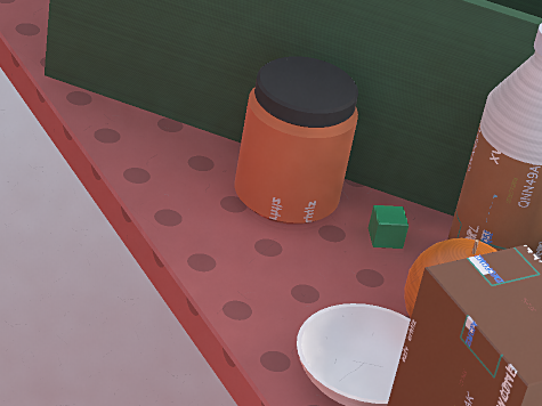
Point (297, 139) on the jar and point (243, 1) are 0.121 m apart.
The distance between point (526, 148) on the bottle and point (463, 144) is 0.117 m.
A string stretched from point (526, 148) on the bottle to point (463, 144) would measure 0.117 m.
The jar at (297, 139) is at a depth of 1.041 m.
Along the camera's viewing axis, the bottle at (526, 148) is 0.98 m out.
